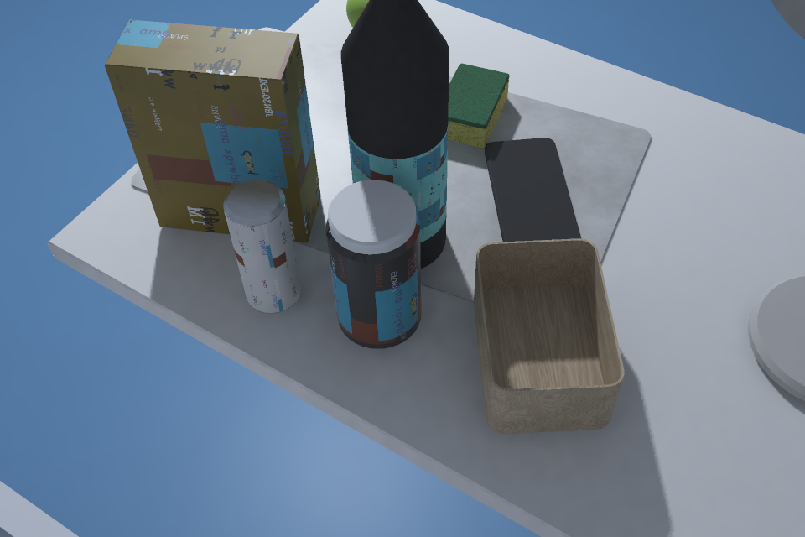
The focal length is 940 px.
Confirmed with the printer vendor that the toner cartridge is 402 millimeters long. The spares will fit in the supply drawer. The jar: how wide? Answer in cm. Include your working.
Distance ≈ 79.2 cm
Opposite edges: (330, 265), (420, 263)
Apparent size = sqrt((420 - 330)^2 + (265 - 263)^2) = 90 px
True size = distance * apparent size / focal length = 79.2 * 90 / 940 = 7.6 cm
